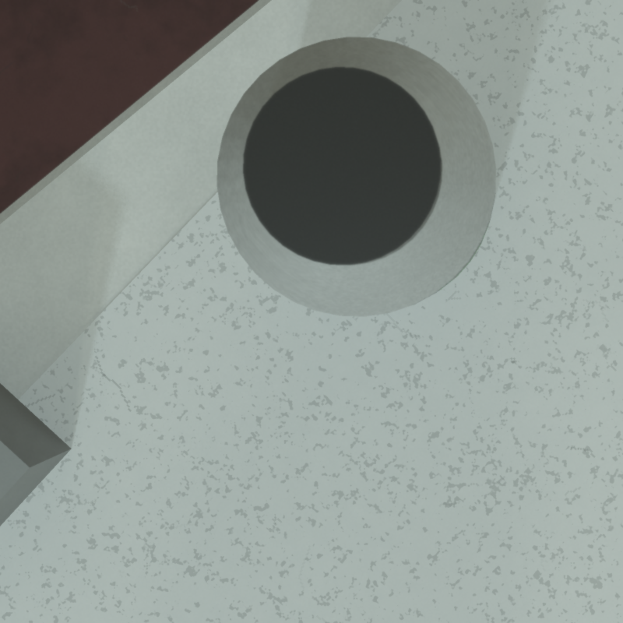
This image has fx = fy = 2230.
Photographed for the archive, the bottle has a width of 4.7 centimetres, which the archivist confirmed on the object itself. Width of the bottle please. 4.7 centimetres.
